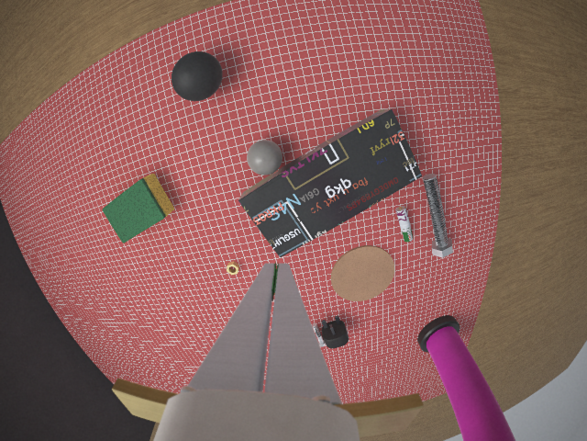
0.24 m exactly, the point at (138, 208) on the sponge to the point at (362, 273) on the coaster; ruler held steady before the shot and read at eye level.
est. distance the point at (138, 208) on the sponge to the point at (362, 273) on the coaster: 0.24 m
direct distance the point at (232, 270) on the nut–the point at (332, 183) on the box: 0.14 m
